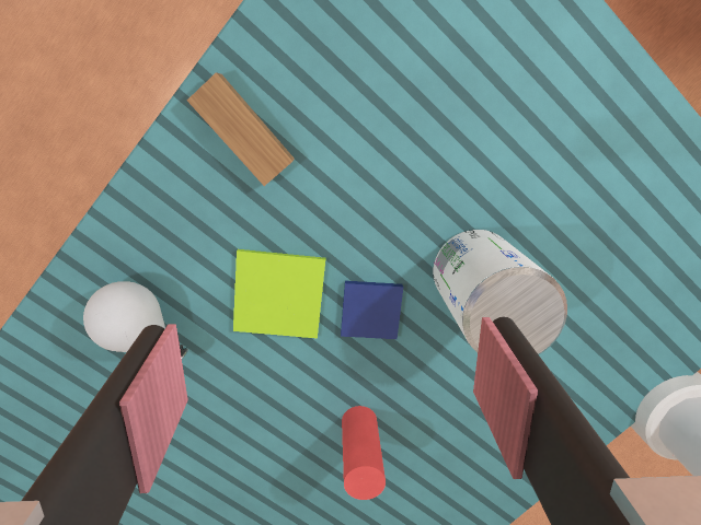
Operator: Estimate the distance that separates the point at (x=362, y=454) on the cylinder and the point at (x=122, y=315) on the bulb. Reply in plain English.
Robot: About 0.23 metres, straight-line.
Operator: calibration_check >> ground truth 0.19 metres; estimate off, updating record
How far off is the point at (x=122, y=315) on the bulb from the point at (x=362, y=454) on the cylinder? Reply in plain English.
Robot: I'll go with the given 0.19 metres.
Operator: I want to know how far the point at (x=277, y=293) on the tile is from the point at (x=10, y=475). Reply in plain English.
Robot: Straight line: 0.29 metres.
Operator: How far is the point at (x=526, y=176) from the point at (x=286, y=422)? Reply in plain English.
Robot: Straight line: 0.27 metres.
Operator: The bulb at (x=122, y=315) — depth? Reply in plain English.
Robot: The depth is 0.31 metres.
